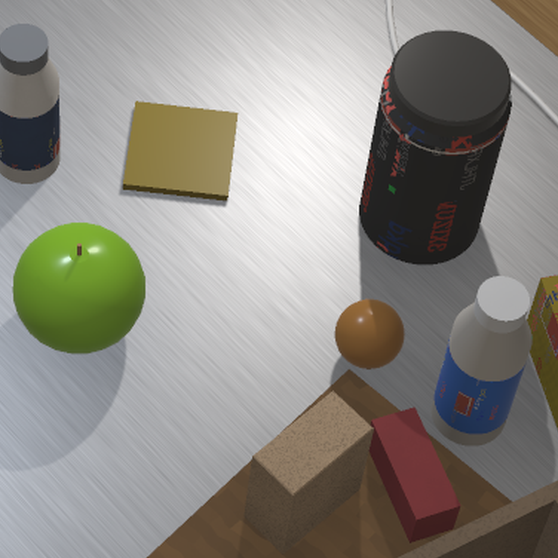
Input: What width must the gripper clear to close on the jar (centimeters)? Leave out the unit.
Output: 7.6
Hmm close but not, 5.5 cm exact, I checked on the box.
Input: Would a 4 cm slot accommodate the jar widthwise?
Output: No
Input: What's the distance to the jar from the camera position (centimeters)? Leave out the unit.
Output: 89.2
